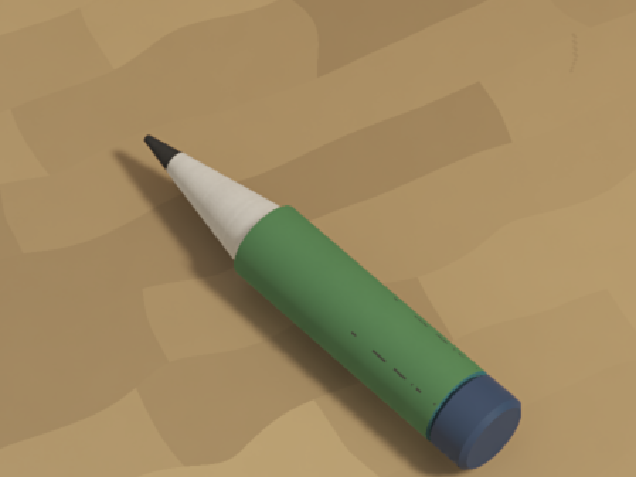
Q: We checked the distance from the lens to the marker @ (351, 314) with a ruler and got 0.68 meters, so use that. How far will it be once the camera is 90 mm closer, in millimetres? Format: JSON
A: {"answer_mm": 590}
